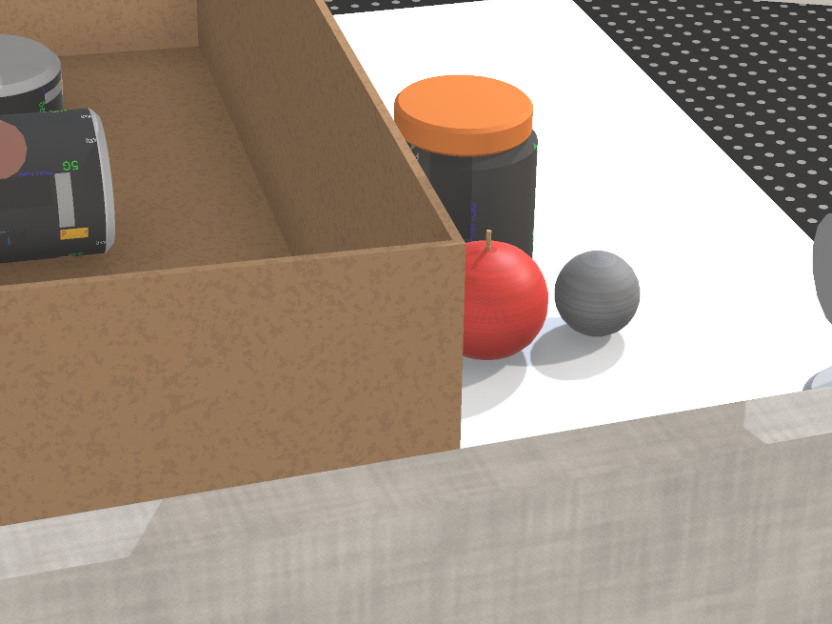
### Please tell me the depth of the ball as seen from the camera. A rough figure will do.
Roughly 110 cm from the viewpoint.

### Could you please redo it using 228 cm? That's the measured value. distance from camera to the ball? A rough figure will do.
I'll go with the given 228 cm.

